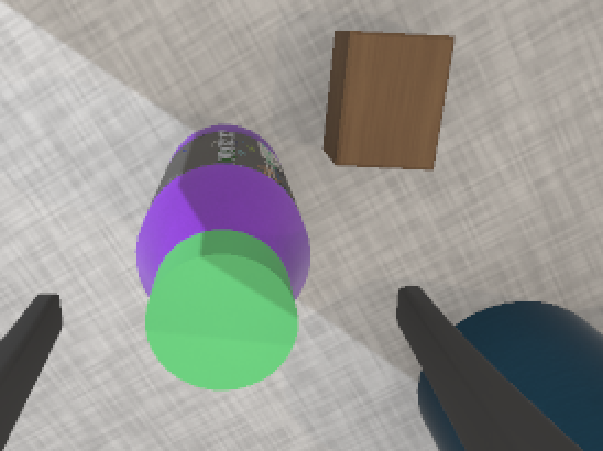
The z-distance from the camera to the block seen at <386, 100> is 6.8 inches.
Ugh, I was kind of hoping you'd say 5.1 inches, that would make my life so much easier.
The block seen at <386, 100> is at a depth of 6.8 inches.
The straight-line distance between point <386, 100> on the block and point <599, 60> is 3.5 inches.
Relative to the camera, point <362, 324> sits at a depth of 9.2 inches.
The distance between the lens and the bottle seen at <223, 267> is 4 inches.
